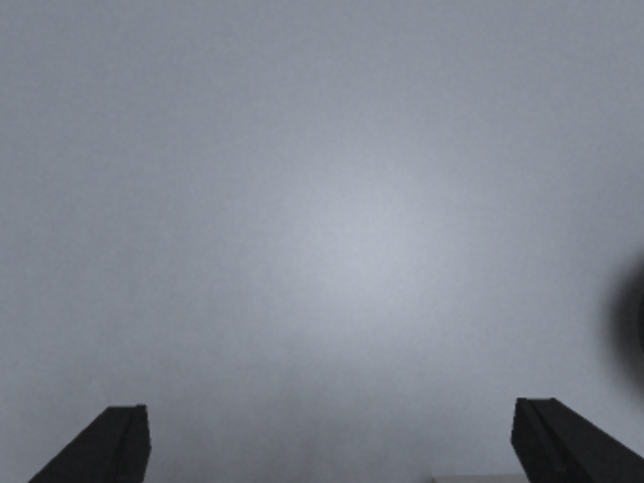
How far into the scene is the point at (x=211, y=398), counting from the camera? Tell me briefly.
It's about 11.6 in away.
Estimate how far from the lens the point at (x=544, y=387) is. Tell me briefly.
The camera is 11.9 in from the point at (x=544, y=387).
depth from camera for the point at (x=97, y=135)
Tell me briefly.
11.9 in.
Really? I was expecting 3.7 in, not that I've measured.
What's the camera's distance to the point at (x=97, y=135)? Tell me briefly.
Roughly 11.9 in.
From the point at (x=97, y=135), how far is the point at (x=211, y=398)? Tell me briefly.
4.5 in or so.
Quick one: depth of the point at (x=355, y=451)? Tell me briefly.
It's roughly 11.6 in from the lens.
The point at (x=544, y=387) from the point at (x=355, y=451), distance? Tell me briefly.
About 3.1 in, straight-line.
